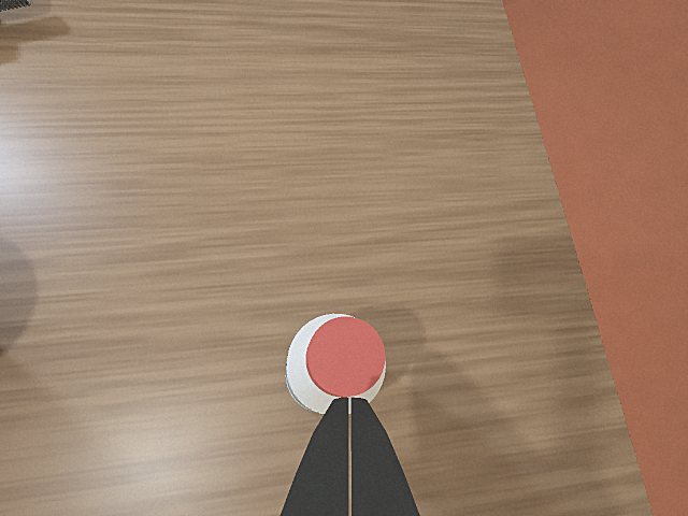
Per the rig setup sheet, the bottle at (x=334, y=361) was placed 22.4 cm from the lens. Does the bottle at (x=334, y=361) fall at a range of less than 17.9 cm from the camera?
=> nope
